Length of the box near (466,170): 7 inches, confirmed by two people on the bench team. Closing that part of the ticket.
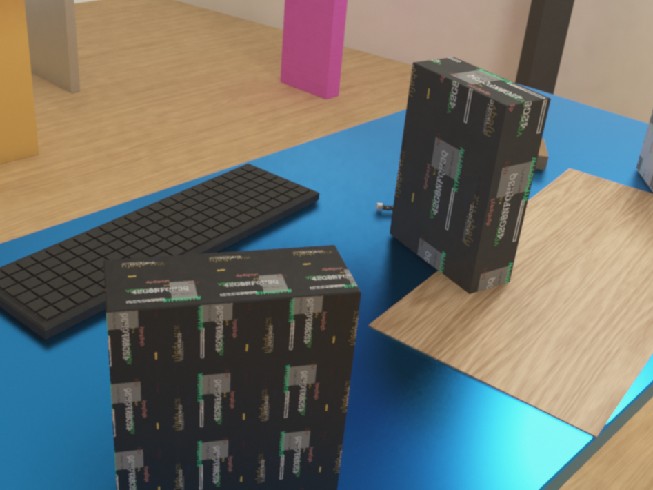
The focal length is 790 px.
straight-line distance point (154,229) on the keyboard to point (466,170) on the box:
11 inches.
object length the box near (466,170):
7 inches.
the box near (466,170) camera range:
26 inches.
